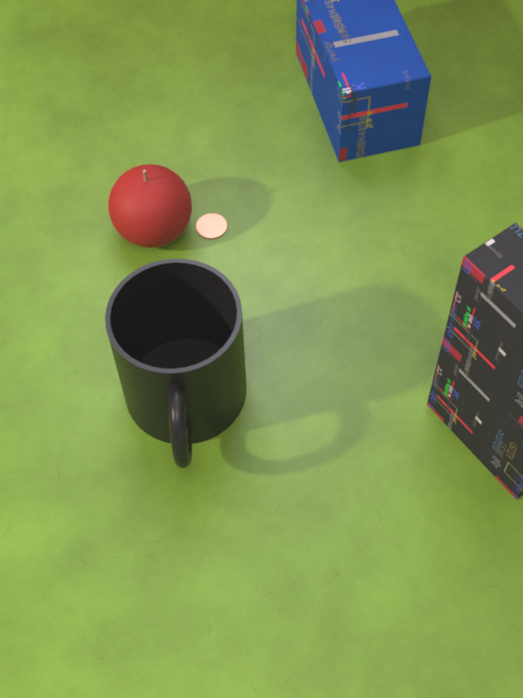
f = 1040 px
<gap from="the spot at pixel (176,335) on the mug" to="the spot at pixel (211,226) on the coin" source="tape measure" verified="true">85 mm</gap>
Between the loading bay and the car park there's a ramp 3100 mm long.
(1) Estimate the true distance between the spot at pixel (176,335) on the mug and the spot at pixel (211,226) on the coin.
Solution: Using the given value, 85 mm.
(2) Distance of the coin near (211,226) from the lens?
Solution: The camera is 640 mm from the coin near (211,226).
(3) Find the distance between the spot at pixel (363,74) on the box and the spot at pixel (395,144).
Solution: It comes to 59 mm.
